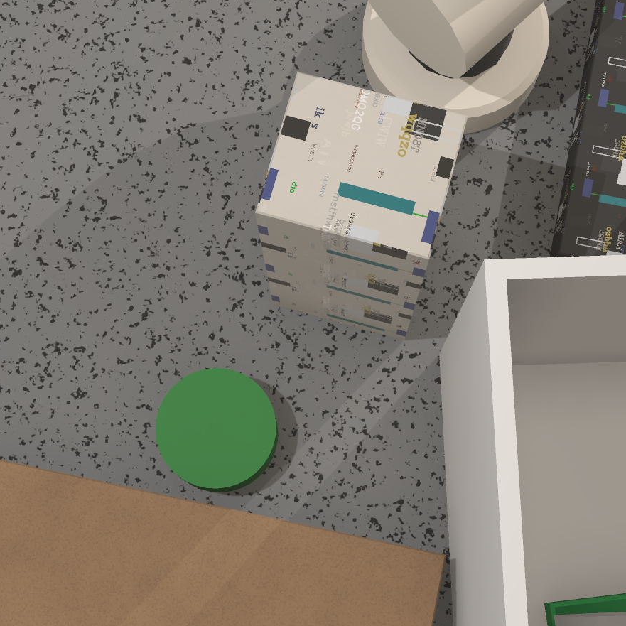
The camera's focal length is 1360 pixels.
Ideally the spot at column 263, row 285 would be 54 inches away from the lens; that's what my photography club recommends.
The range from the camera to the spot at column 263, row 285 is 30 inches.
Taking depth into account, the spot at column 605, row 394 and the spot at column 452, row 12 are 9 inches apart.
